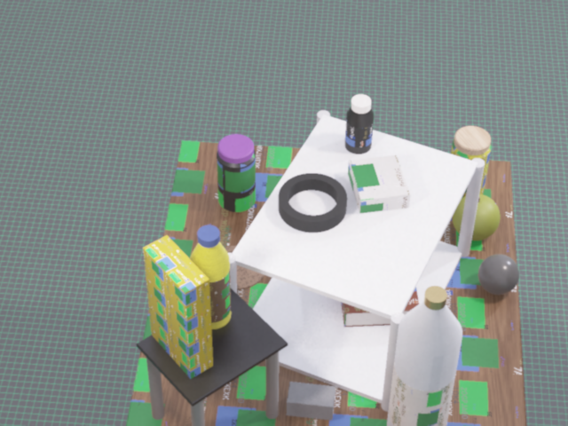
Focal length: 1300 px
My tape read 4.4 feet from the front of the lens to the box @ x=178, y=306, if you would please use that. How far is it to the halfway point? 2.2 feet.
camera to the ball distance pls 5.4 feet.
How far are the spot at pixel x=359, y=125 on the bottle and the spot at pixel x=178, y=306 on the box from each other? 1.2 feet.
